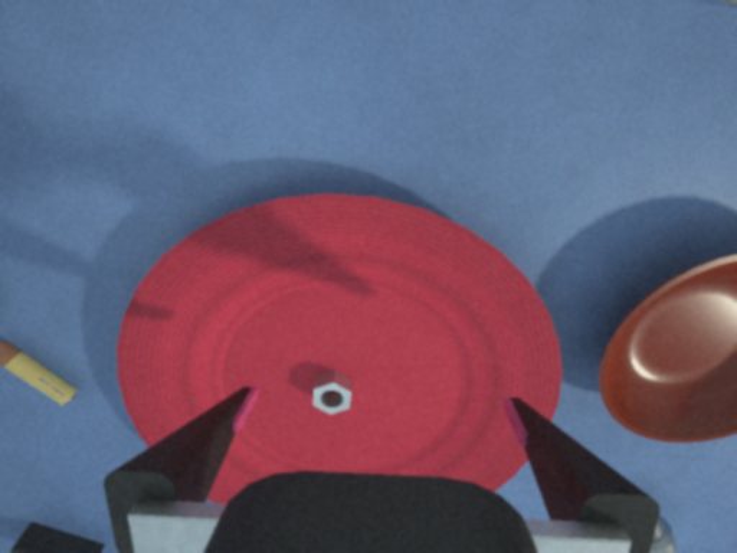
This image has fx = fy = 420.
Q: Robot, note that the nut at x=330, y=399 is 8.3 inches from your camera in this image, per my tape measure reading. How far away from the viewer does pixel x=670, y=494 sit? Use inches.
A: 10 inches from the camera.
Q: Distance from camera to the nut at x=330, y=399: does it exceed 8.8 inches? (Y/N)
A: N
